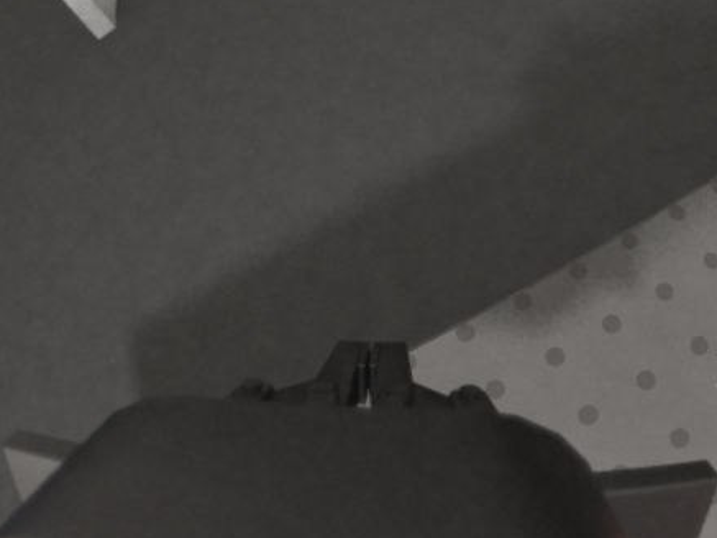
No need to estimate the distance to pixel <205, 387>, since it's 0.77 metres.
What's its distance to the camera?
0.77 metres

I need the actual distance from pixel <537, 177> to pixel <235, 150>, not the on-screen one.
about 0.546 metres

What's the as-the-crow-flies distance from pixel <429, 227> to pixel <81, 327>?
about 0.68 metres

